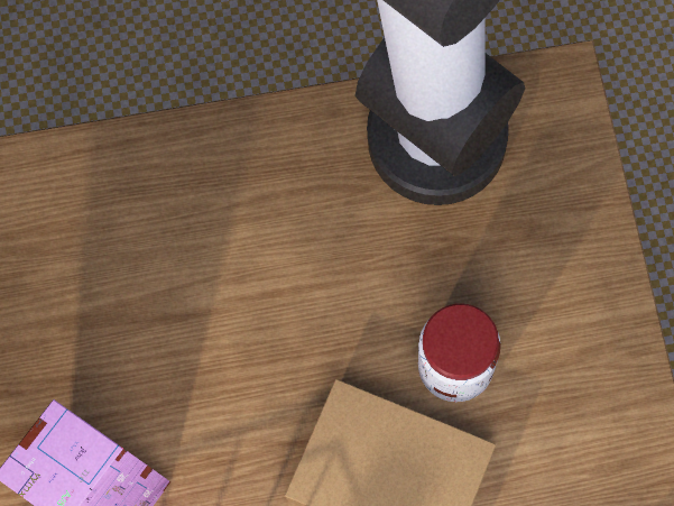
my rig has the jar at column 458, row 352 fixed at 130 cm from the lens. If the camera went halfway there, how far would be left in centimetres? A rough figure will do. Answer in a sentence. It works out to 65 cm.
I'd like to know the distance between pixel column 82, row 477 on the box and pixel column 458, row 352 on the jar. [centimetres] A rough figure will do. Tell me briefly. 38 cm
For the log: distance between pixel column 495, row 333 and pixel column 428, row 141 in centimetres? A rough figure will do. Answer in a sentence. I get 21 cm.
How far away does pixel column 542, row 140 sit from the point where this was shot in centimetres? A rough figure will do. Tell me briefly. 149 cm.
